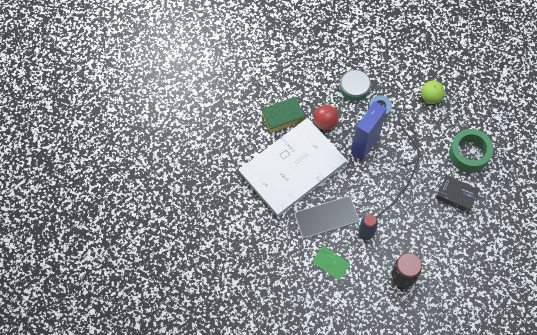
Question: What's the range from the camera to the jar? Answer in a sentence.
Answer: The depth is 2.08 meters.

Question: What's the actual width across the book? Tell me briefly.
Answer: 0.17 meters, roughly.

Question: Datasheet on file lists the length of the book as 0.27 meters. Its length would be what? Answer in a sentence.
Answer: It's 0.27 meters long.

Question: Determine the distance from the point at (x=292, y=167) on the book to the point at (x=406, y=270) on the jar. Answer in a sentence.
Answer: I get 0.46 meters.

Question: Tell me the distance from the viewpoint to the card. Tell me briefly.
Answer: 2.4 meters.

